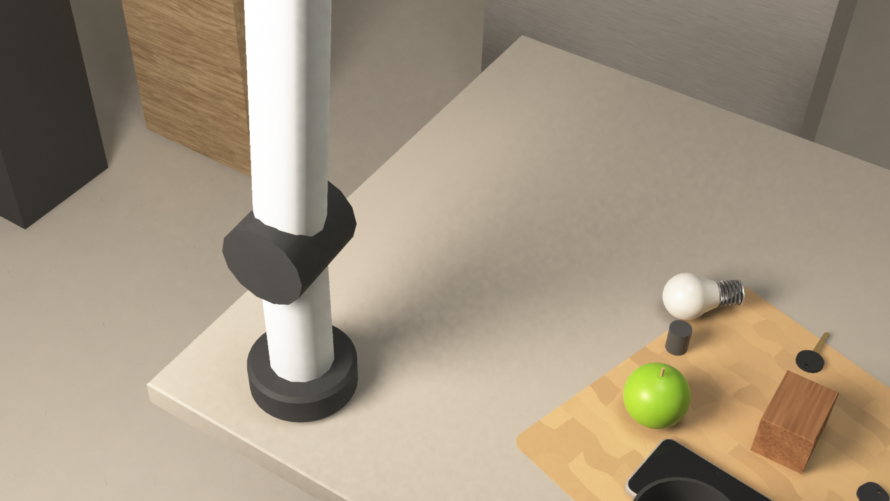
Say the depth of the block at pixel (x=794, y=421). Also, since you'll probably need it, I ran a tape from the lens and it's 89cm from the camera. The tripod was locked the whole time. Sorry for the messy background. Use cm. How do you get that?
Depth = 89.0 cm (your figure)
So the depth is 89.0 cm.
